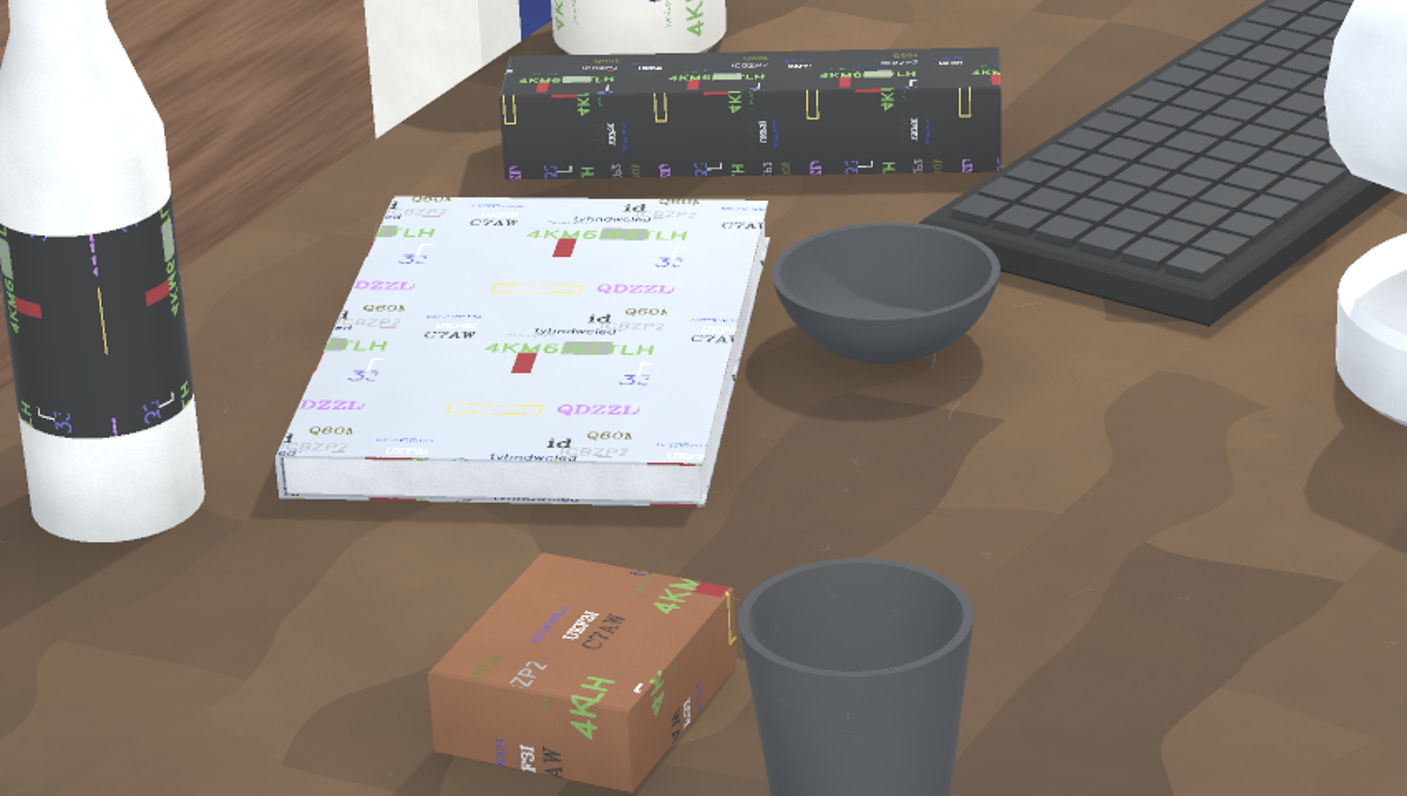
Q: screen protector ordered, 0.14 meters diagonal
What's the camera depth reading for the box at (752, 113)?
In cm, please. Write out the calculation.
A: True size ≈ 20.0 cm
Endpoints: (501, 118), (999, 109)
Apparent size = √((999 - 501)² + (118 - 109)²) = 498 px
Focal length ≈ 3960 px
Distance = focal length × true size / apparent size = 3960 × 20.0 / 498 = 159.0 cm
